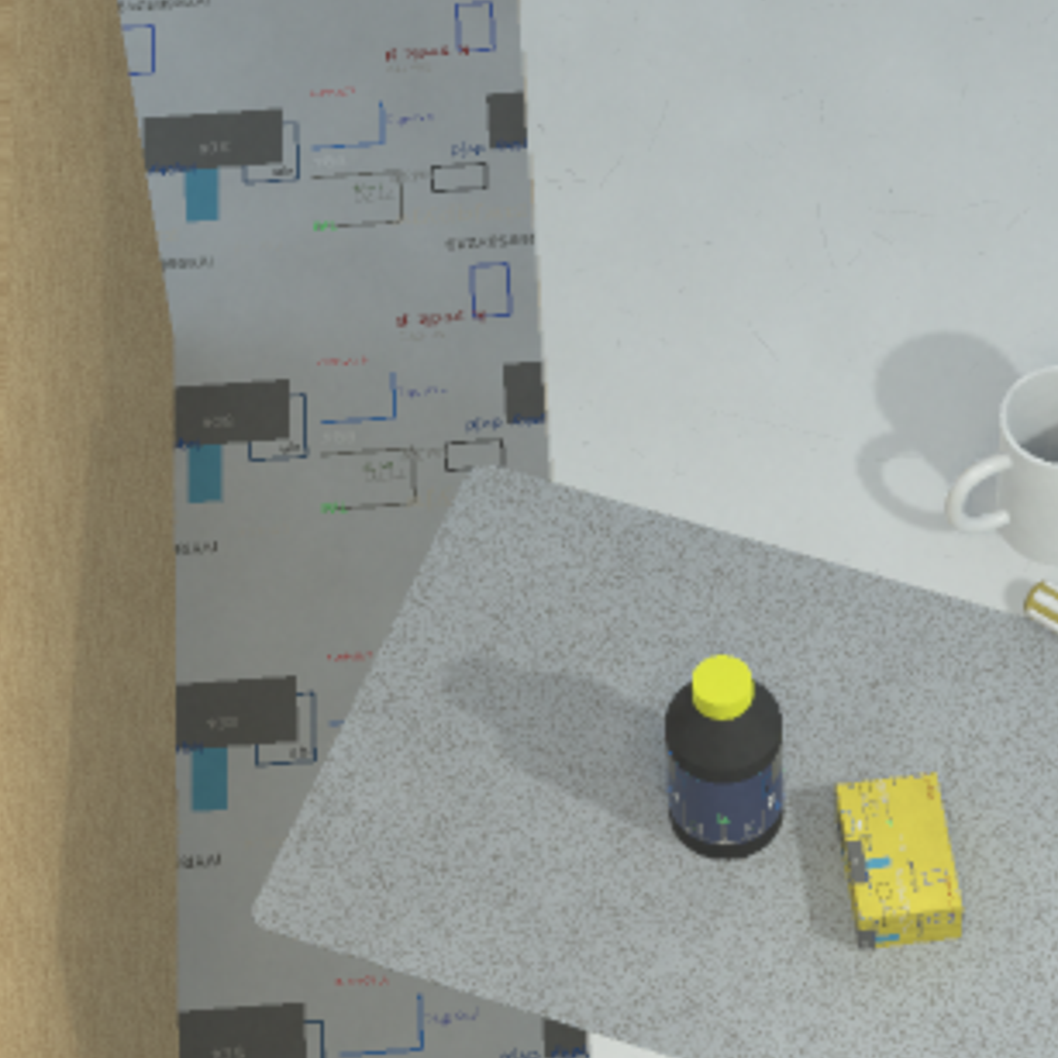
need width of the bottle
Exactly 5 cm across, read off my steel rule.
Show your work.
True size ≈ 5.0 cm (from the question)
So the width is 5.0 cm.
